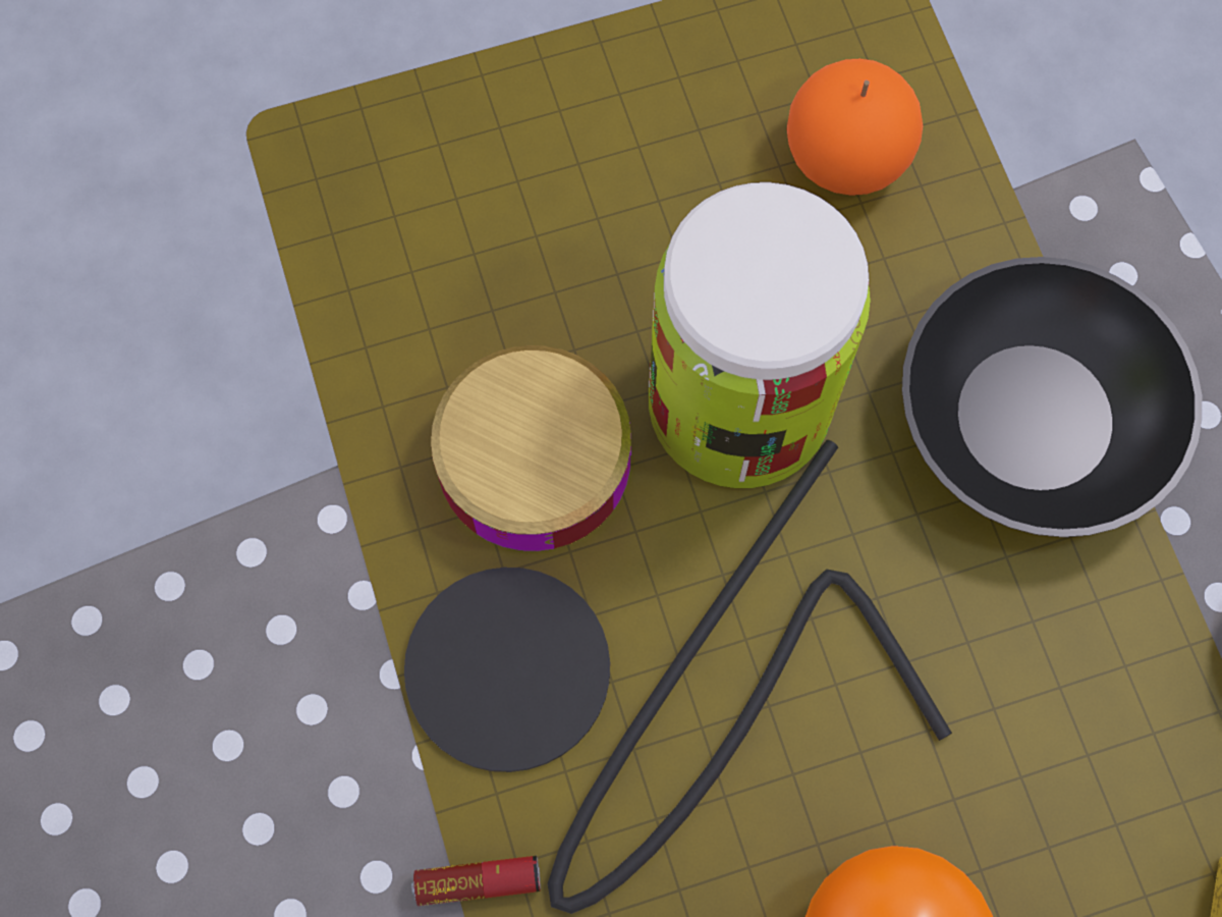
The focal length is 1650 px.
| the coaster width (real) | 86 millimetres |
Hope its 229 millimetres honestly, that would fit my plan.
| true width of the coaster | 86 millimetres |
